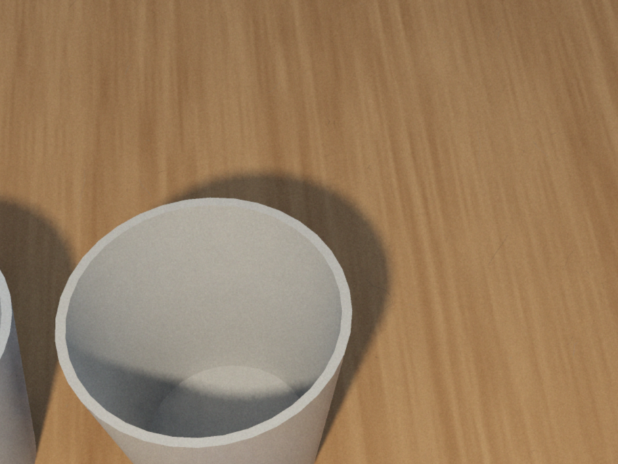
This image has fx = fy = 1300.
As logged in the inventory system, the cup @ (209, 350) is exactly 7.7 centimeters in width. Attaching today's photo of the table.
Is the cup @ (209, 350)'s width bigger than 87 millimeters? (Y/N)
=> N
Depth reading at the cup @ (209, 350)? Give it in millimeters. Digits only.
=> 410
